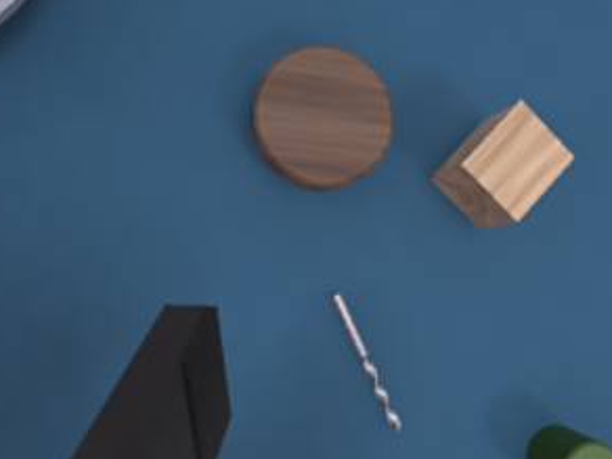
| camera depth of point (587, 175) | 329 mm |
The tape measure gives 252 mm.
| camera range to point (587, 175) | 252 mm |
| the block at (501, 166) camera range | 213 mm |
